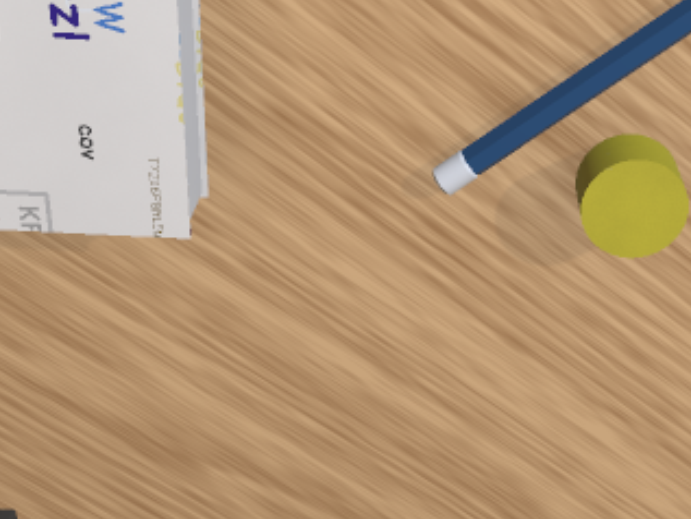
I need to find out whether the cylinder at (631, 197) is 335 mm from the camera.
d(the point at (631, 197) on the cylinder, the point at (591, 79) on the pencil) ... 39 mm
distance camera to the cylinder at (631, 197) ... 387 mm
